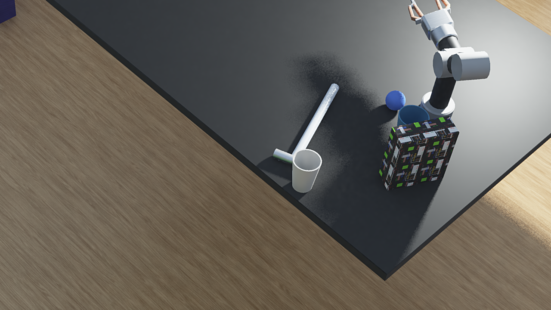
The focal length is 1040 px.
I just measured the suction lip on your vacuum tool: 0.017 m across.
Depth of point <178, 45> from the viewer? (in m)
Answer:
3.03
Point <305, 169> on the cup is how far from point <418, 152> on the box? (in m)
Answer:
0.3
